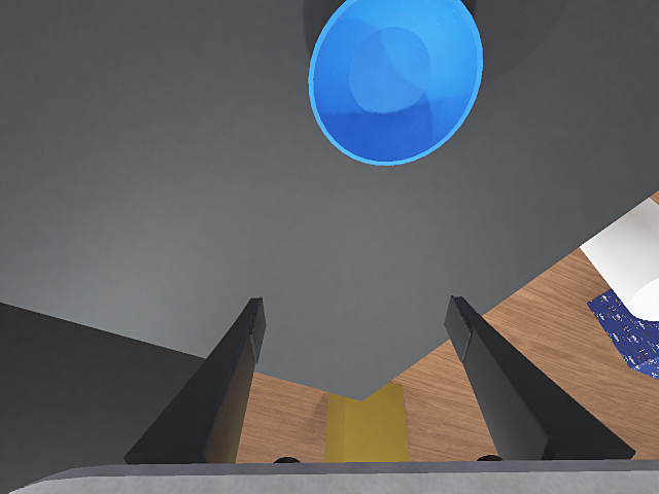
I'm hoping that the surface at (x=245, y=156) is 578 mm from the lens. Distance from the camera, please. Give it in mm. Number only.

273

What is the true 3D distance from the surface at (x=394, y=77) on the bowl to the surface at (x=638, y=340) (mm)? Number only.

1361

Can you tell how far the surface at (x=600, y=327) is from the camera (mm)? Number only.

1348

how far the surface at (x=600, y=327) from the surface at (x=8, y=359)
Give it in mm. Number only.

2188

